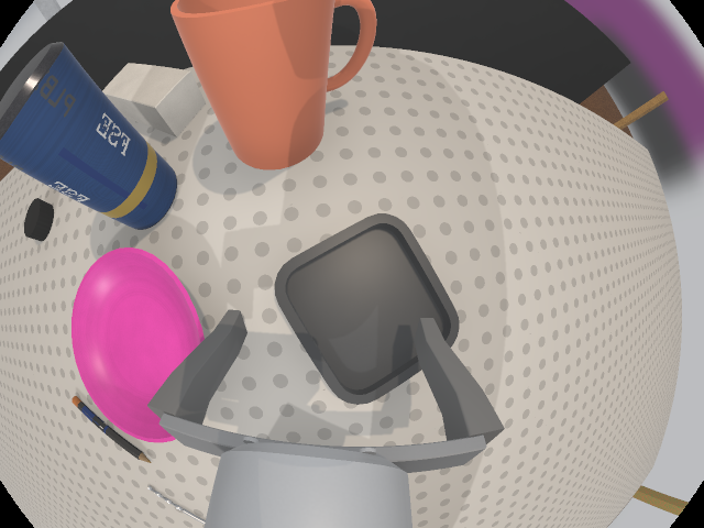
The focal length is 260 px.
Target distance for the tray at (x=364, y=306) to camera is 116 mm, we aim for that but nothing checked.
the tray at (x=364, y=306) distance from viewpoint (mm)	151
